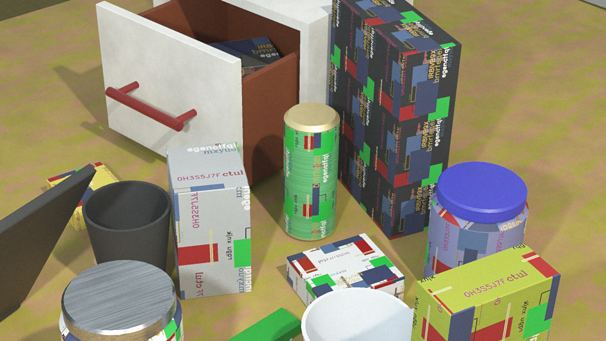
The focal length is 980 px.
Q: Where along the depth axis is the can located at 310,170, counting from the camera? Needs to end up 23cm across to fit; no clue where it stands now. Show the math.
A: Real size ≈ 5.2 cm
Edge pixels: (283, 171), (337, 171)
Size in the image = 337 − 283 = 54 px
Depth = focal length × real size ÷ size in the image = 980 × 5.2 ÷ 54 = 94.4 cm
